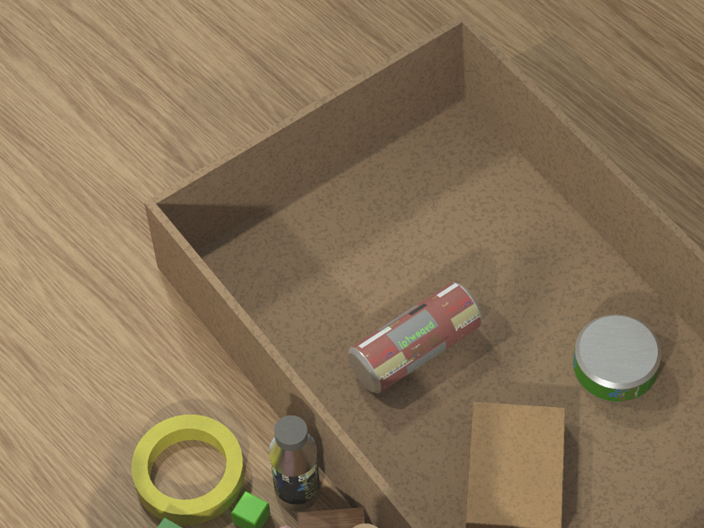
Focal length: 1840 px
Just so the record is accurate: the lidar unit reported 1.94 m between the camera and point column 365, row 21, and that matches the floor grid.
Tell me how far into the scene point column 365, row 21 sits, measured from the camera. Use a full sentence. Measured from the camera, point column 365, row 21 is 1.94 m away.
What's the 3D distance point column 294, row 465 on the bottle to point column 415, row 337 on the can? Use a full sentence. Point column 294, row 465 on the bottle and point column 415, row 337 on the can are 0.18 m apart.
